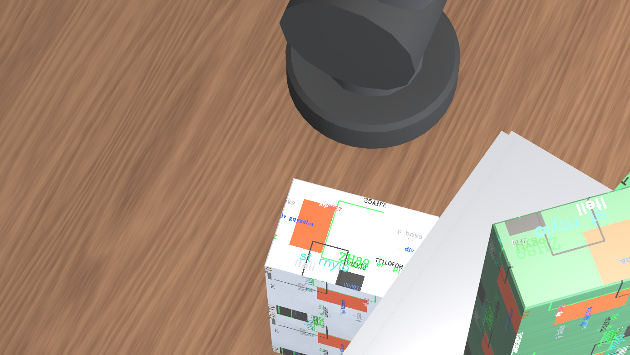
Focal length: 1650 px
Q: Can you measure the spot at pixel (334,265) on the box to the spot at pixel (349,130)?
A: roughly 208 mm
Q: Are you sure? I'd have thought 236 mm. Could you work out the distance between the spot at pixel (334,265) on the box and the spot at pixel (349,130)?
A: Around 208 mm.
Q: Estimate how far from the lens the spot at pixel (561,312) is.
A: Depth: 709 mm.
